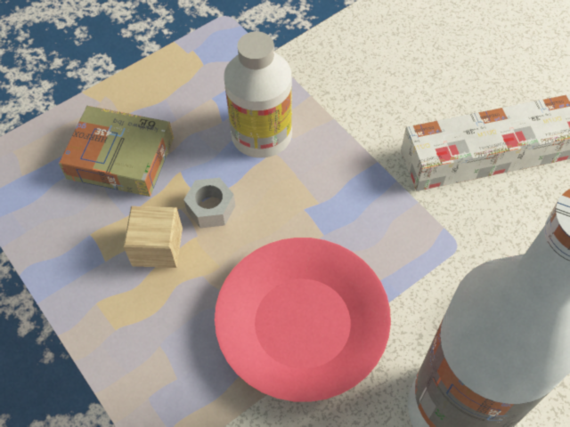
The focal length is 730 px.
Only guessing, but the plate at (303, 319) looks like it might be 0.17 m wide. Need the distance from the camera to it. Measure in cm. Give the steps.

True span ≈ 14.0 cm
Endpoints: (215, 319), (390, 319)
Span in the image = 390 - 215 = 175 px
Depth = focal length × true span / span in the image = 730 × 14.0 / 175 = 58.4 cm
